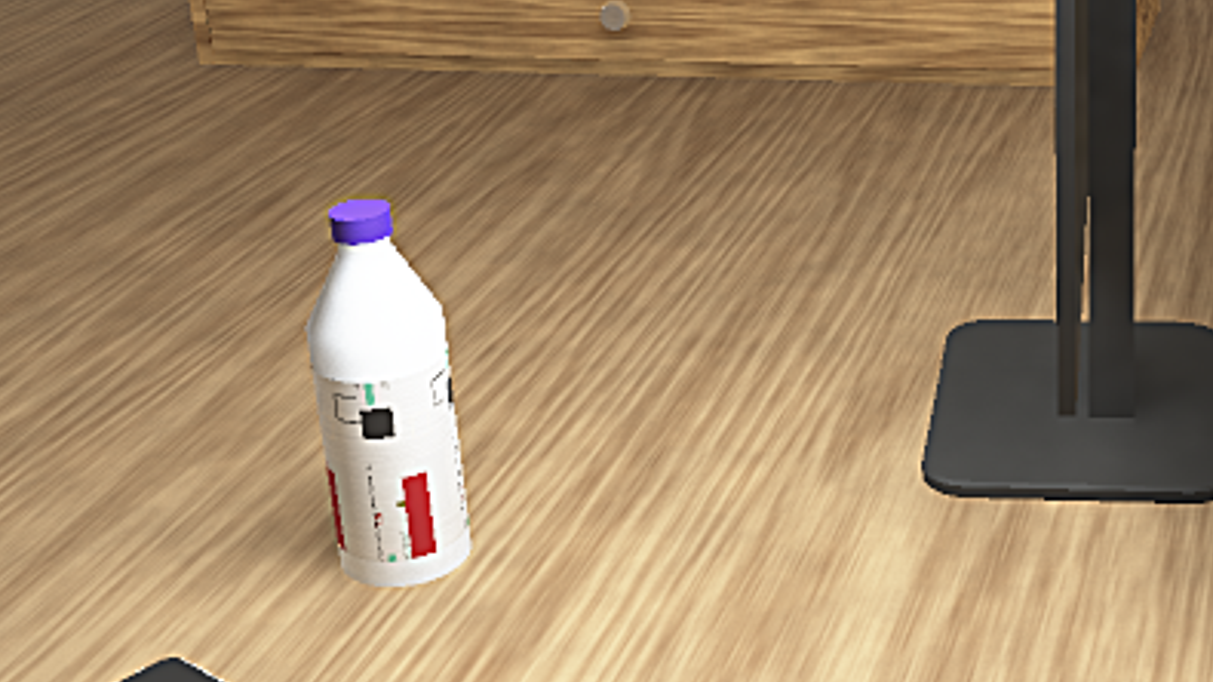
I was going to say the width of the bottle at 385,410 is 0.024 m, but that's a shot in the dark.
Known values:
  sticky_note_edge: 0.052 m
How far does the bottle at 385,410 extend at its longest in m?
0.202
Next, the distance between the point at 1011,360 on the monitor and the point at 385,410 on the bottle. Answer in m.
0.407
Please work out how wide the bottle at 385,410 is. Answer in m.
0.067
